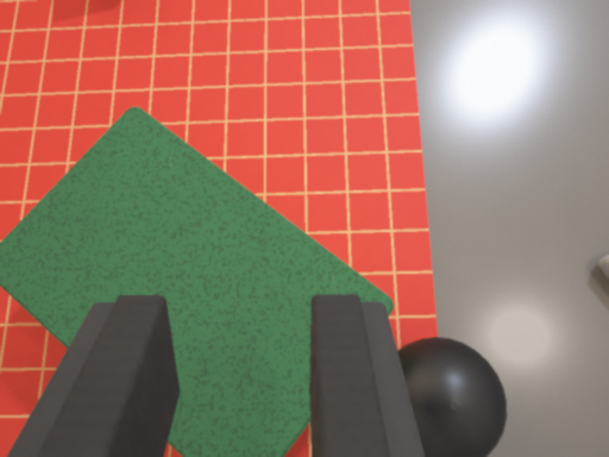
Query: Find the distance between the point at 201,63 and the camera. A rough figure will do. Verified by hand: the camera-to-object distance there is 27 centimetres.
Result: 27 centimetres.
